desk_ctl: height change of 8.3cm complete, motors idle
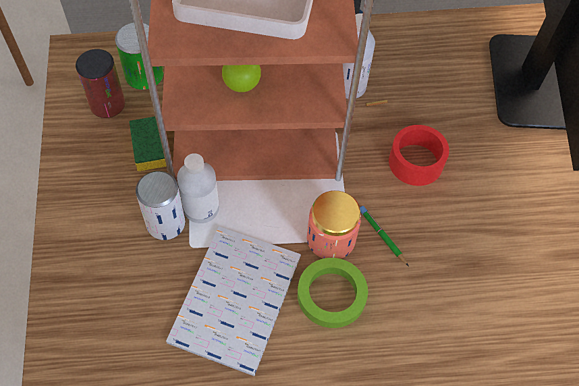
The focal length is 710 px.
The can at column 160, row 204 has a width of 6.3cm.
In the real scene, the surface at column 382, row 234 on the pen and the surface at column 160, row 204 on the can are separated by 37.3cm, point to point.
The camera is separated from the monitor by 122.1cm.
